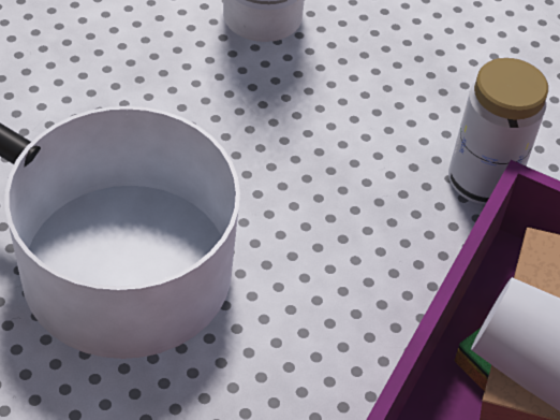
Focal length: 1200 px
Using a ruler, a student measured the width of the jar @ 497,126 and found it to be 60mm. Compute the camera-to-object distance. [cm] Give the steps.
True size = 6.0 cm (from the question)
Endpoints: (462, 119), (534, 143)
Size in pixels = √((534 - 462)² + (143 - 119)²) = 76 px
Distance = focal length × true size / size in pixels = 1200 × 6.0 / 76 = 94.7 cm
